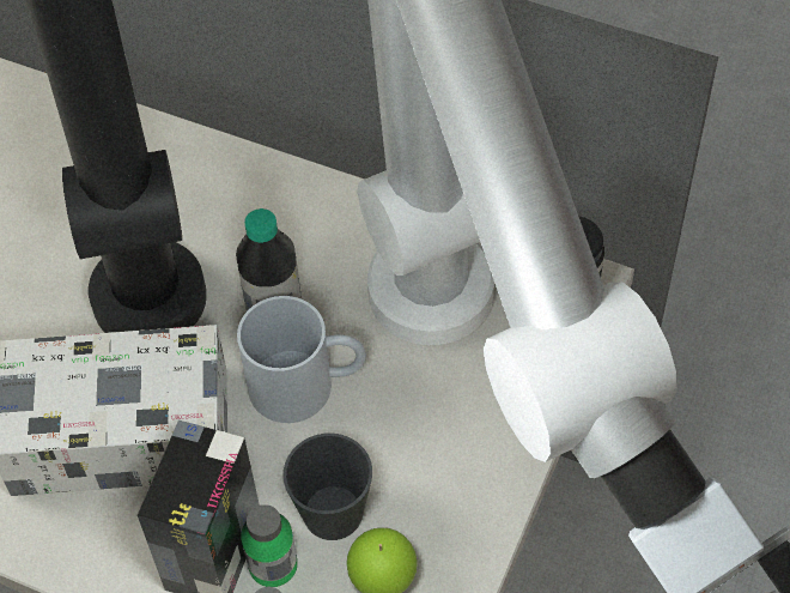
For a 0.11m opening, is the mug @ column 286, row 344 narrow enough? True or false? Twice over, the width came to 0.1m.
True
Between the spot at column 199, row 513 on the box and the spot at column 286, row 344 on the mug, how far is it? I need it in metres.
0.26
